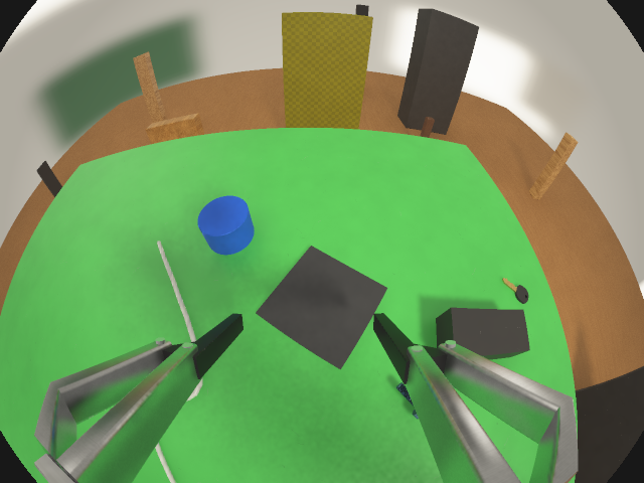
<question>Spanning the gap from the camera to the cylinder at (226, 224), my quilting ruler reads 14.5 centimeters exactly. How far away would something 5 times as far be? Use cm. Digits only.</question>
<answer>72.5</answer>
